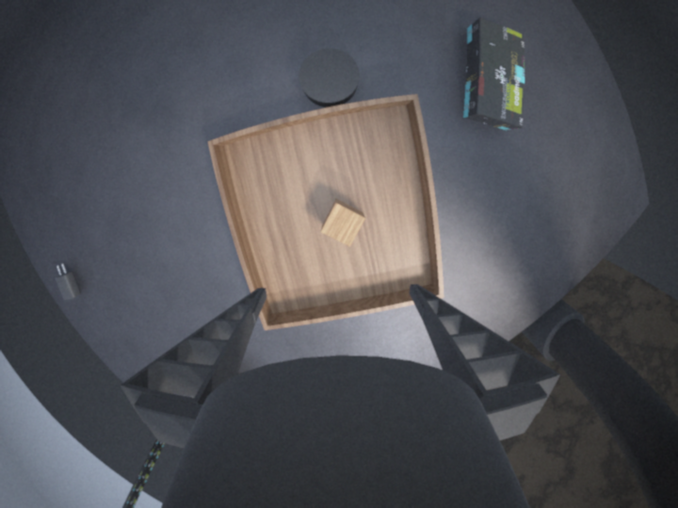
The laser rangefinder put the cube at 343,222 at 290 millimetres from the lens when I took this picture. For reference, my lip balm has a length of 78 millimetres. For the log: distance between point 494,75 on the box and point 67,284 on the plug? I get 717 millimetres.
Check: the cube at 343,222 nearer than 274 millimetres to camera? no
